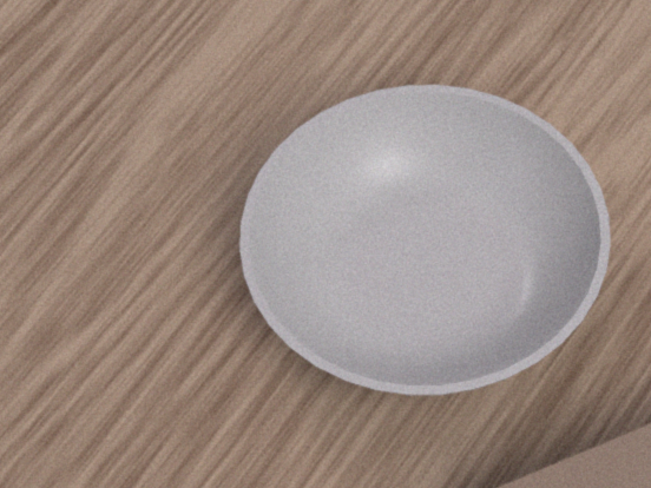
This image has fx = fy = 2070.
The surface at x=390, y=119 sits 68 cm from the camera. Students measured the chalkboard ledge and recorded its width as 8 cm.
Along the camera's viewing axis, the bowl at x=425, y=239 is 67 cm out.
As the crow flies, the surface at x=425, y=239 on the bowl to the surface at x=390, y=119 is 4 cm.
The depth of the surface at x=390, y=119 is 68 cm.
